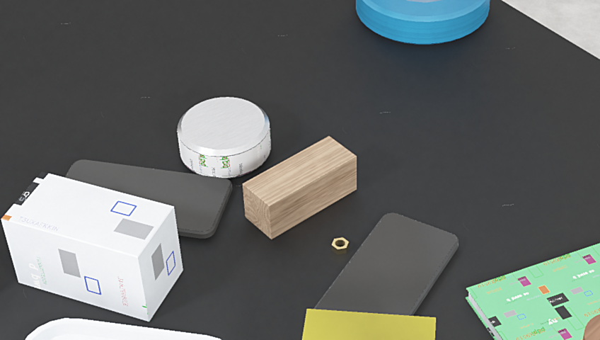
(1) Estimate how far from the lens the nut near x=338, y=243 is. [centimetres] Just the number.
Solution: 99.7
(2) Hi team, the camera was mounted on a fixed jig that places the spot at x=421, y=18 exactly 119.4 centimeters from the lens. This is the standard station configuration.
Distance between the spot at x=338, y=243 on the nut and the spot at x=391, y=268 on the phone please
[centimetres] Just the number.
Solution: 5.7
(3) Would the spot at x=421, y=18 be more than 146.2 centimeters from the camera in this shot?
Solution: no
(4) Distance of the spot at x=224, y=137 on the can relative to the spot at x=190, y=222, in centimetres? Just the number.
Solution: 9
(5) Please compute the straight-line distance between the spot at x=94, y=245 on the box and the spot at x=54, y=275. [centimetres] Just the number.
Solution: 6.9
